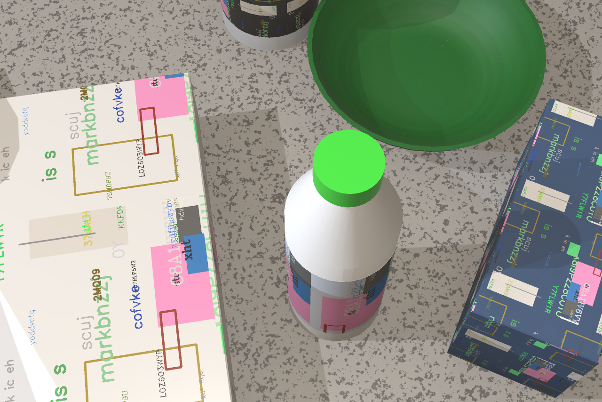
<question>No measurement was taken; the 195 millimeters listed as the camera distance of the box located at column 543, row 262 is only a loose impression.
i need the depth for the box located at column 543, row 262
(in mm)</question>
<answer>428 millimeters</answer>
